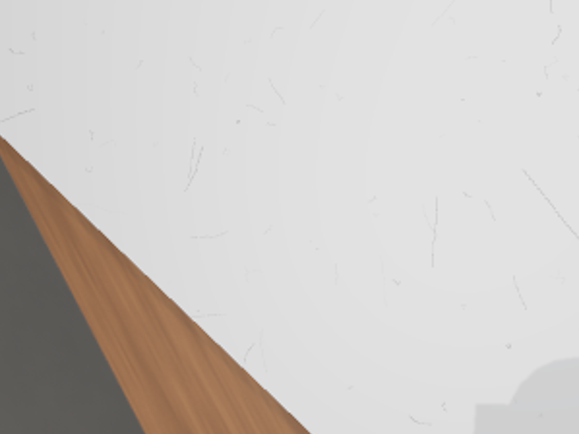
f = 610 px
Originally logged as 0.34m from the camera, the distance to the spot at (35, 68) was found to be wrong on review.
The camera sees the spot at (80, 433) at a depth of 0.557m.
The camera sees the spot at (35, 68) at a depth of 0.237m.
